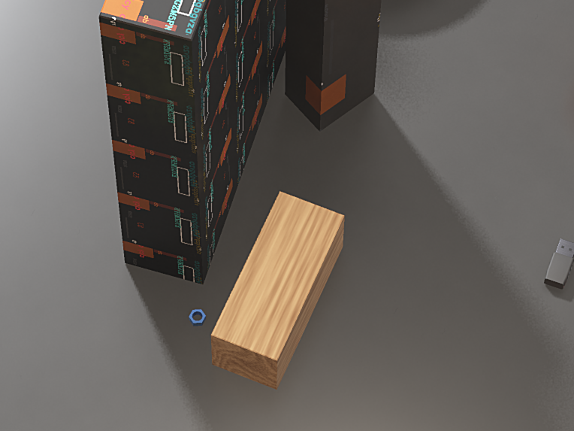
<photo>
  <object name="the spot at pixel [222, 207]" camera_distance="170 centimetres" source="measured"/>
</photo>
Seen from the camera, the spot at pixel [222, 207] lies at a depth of 170 centimetres.
